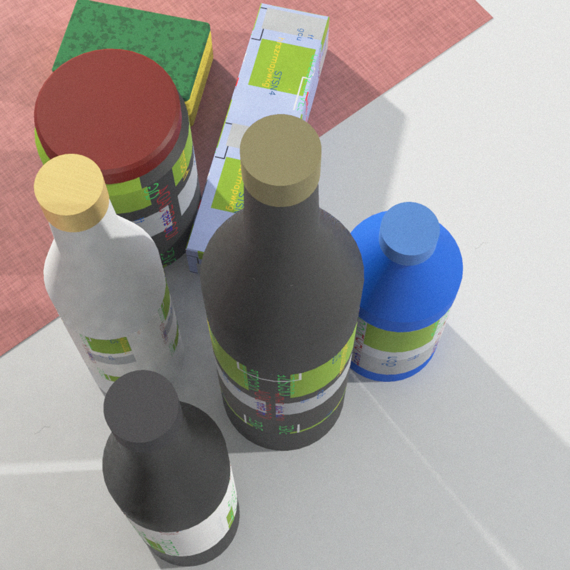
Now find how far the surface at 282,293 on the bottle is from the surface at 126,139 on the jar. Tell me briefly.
Just about 17.1 cm.

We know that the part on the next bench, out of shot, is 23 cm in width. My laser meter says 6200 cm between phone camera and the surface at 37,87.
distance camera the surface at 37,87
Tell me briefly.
6200 cm can't be right. It looks like about 76.1 cm.

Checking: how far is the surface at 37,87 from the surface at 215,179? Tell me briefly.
Around 16.3 cm.

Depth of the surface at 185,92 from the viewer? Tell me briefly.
Close to 71.3 cm.

